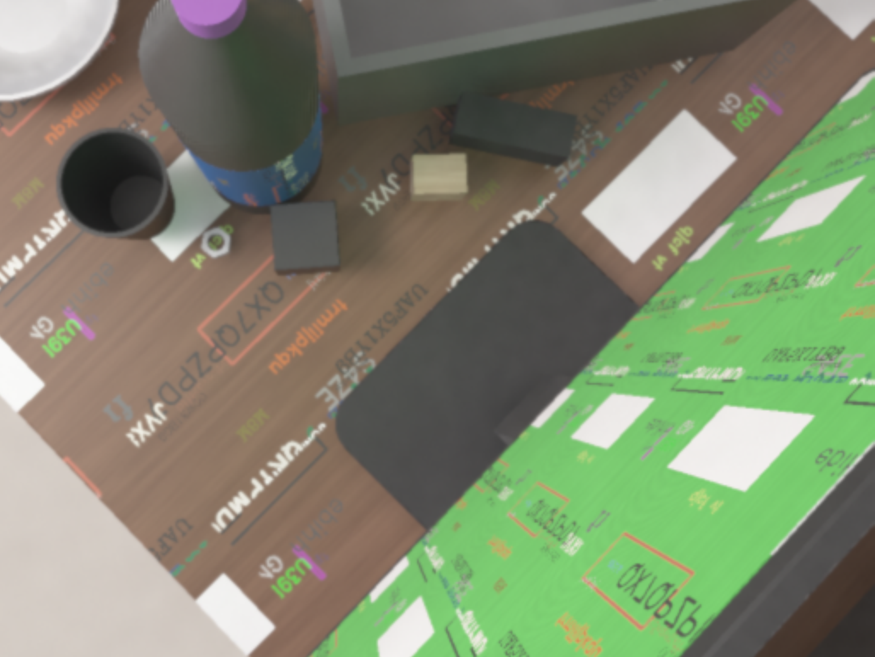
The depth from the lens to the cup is 69 centimetres.
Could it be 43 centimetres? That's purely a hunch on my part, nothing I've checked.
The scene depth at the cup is 69 centimetres.
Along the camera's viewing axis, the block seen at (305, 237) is 65 centimetres out.
